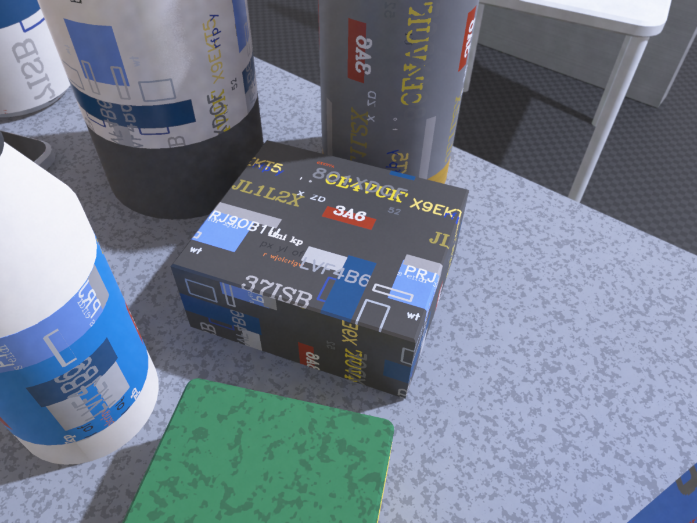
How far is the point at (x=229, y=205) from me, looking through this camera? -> 0.216 m.
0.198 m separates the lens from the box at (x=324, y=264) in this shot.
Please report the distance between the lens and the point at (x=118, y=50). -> 0.202 m.
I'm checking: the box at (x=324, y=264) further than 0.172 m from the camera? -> Yes.
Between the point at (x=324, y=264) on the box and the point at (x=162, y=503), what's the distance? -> 0.088 m.
